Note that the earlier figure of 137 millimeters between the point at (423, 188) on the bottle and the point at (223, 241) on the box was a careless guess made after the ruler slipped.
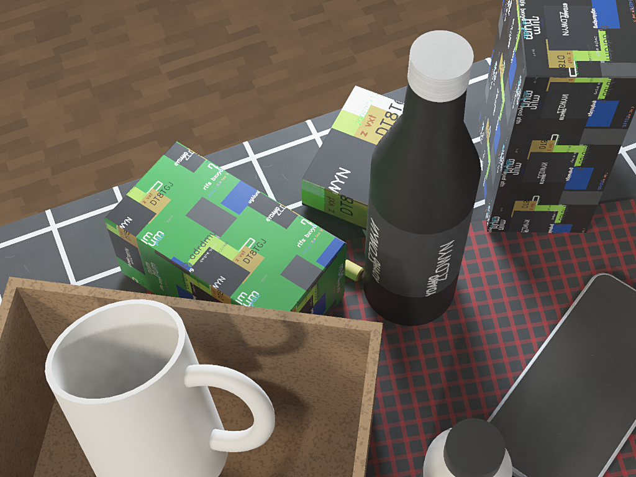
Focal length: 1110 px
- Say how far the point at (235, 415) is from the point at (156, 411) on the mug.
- Approximately 177 millimeters.
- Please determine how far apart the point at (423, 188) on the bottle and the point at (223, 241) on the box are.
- Looks like 141 millimeters.
